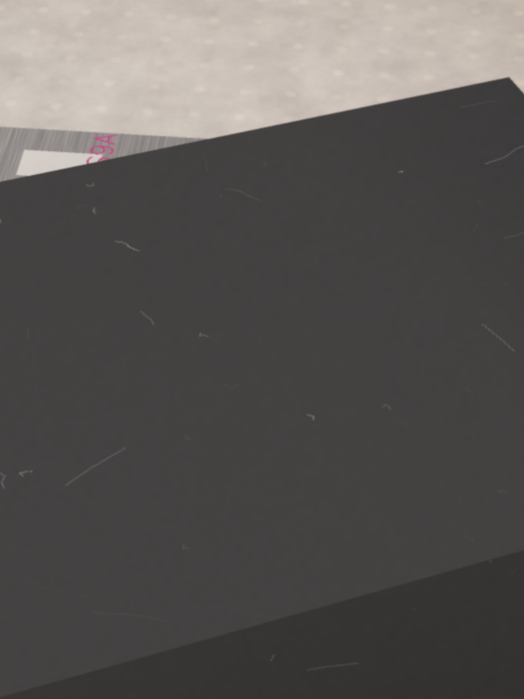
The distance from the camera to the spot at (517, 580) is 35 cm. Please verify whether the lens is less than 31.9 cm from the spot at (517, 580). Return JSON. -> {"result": false}
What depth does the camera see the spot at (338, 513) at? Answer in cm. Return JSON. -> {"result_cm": 35.1}
